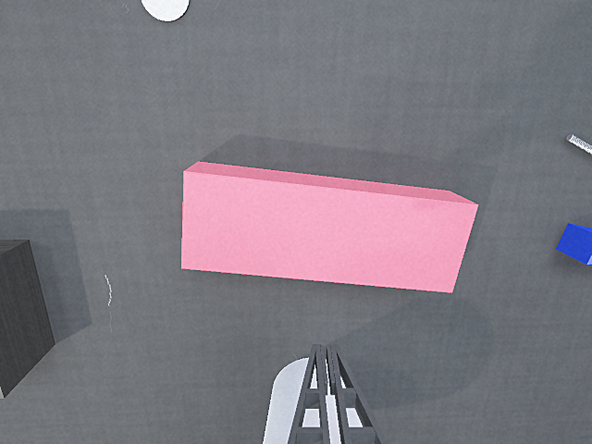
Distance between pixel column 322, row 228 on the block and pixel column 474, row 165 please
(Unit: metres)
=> about 0.105 m
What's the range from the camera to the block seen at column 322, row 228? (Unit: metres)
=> about 0.179 m
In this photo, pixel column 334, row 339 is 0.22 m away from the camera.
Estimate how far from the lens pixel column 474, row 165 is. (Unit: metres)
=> about 0.189 m
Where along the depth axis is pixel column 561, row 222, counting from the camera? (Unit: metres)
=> about 0.202 m
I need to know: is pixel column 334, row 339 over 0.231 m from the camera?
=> no
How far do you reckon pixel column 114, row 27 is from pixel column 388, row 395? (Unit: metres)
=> about 0.268 m
